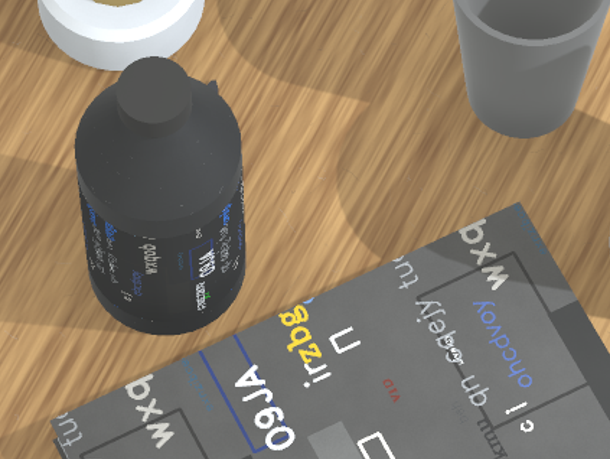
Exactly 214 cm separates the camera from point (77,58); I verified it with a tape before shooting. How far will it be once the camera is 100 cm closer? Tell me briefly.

Going by the figure you gave, it's 114 cm.

